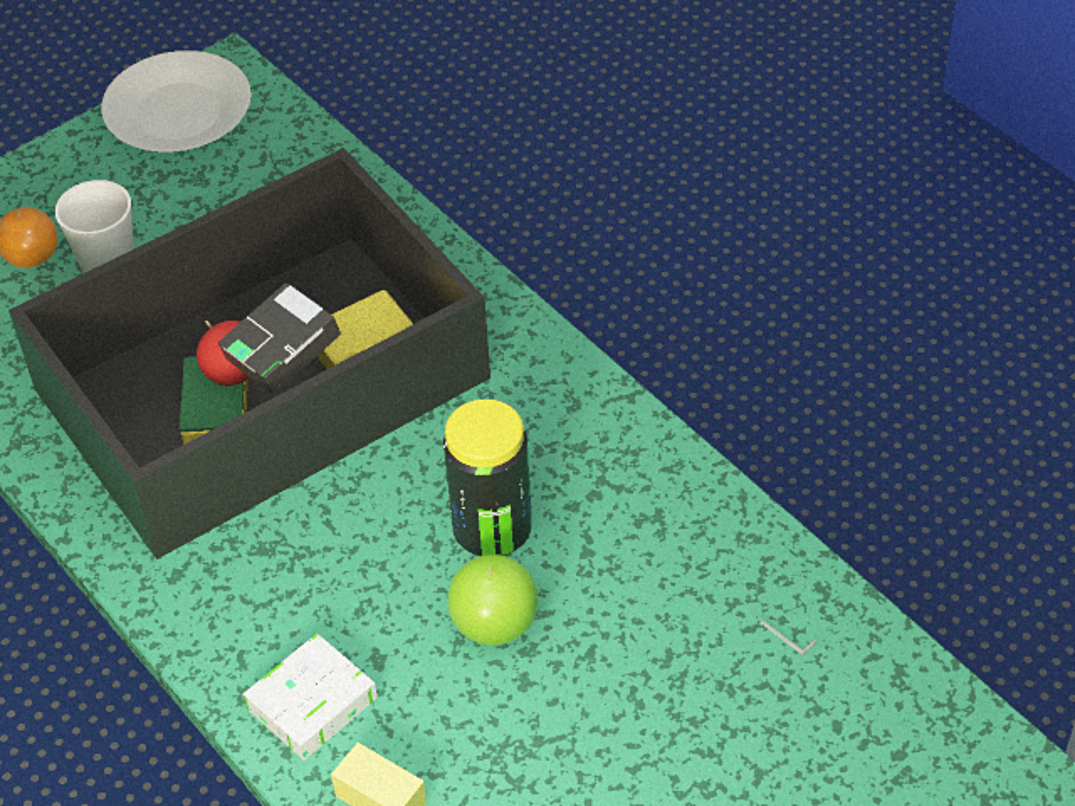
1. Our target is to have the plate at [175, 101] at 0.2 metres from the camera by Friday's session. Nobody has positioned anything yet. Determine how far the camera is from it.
2.41 metres.
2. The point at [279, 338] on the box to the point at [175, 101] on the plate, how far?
0.51 metres.
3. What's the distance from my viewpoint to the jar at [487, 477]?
1.89 metres.
